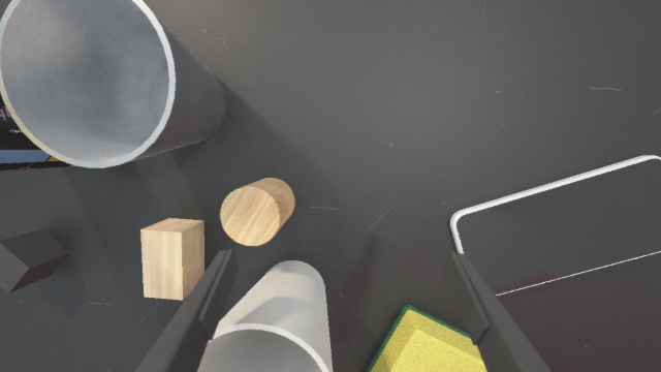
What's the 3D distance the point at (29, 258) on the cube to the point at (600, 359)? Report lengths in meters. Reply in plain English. They're about 0.471 meters apart.
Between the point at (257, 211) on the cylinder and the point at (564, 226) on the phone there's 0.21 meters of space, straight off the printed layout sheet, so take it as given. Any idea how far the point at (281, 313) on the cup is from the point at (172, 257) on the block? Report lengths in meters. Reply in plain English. It comes to 0.1 meters.
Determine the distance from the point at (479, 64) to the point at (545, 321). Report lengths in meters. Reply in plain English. Straight line: 0.201 meters.
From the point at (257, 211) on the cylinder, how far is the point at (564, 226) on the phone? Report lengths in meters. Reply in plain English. Straight line: 0.21 meters.
